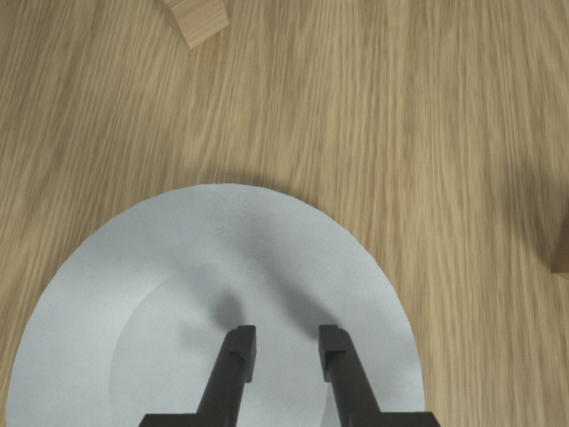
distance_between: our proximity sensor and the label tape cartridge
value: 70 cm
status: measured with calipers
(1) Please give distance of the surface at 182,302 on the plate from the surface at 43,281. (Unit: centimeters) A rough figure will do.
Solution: 8 cm
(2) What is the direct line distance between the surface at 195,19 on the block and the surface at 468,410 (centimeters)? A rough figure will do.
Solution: 26 cm
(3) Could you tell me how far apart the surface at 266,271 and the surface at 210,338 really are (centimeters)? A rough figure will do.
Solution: 4 cm
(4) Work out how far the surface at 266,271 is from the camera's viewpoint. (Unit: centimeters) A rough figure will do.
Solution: 14 cm
